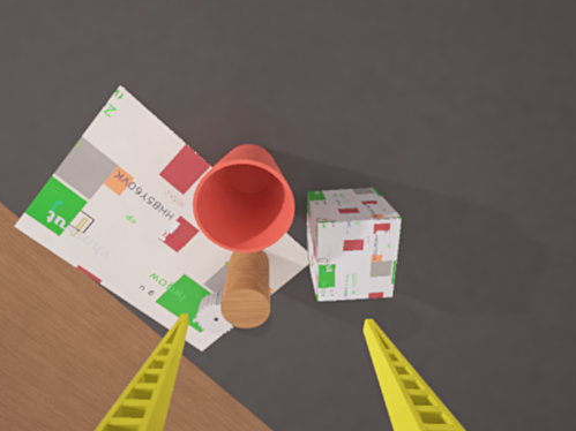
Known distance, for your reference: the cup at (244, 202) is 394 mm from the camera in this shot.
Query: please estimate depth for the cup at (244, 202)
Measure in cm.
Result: 39.4 cm
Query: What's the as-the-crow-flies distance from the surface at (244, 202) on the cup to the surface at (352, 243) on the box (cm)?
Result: 13.8 cm
